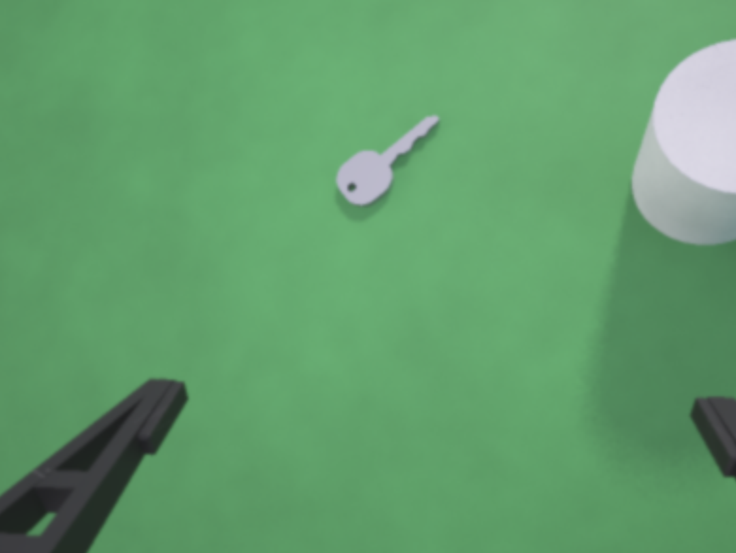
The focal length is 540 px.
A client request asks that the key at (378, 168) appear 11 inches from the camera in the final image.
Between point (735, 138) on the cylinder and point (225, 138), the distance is 8 inches.
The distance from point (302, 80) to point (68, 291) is 5 inches.
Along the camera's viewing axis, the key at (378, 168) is 8 inches out.
